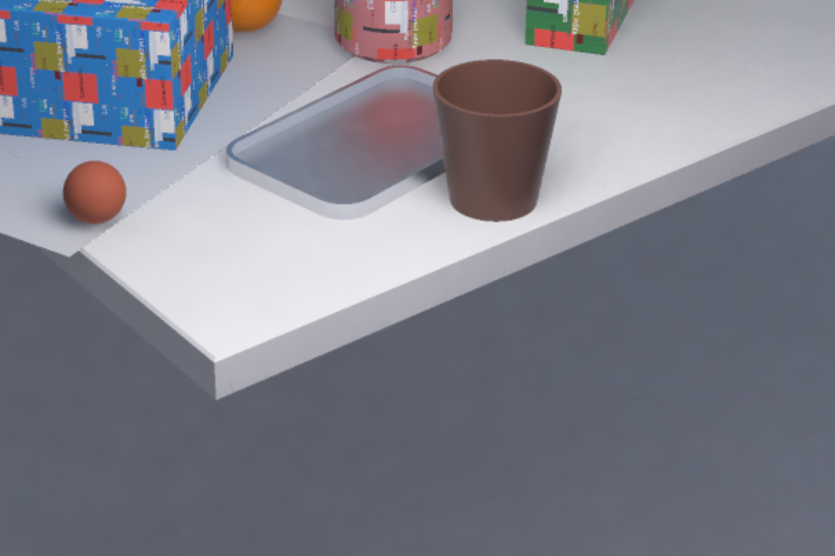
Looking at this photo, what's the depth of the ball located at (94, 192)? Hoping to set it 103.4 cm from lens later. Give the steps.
Physical span ≈ 3.9 cm
Edge pixels: (72, 214), (116, 170)
Apparent span = √((116 − 72)² + (214 − 170)²) = 62 px
Focal length ≈ 1890 px
Depth = focal length × physical span / apparent span = 1890 × 3.9 / 62 = 118.9 cm
